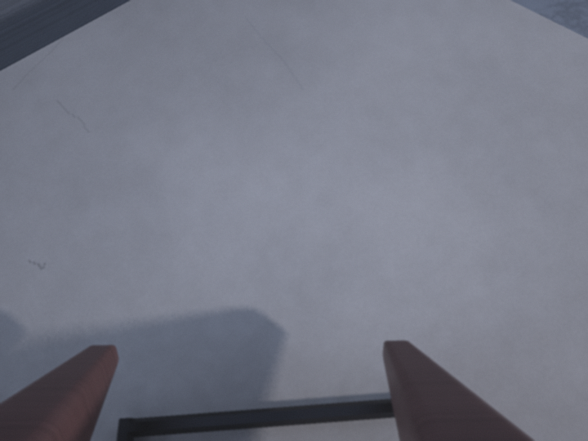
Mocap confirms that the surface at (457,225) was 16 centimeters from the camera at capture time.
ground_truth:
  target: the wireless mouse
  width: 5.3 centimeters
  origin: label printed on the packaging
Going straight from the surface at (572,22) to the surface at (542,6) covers 11.4 centimeters.
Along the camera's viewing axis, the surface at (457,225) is 16 centimeters out.
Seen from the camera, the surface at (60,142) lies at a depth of 18.8 centimeters.
